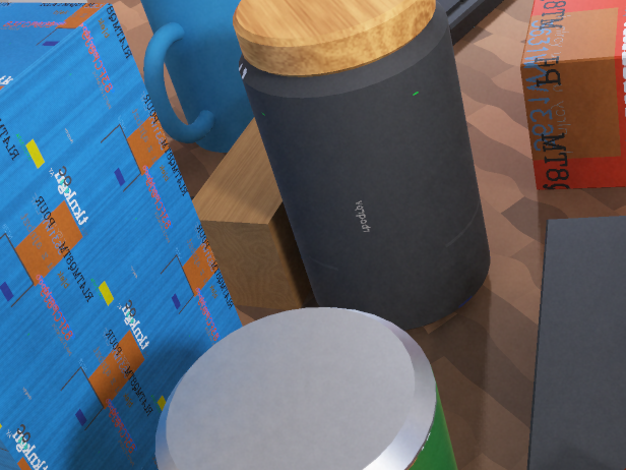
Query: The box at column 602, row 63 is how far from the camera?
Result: Maybe 0.402 metres.
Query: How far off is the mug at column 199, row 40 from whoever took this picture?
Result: I'd estimate 0.506 metres.
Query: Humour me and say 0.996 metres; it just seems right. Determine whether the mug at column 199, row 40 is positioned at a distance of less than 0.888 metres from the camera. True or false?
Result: True
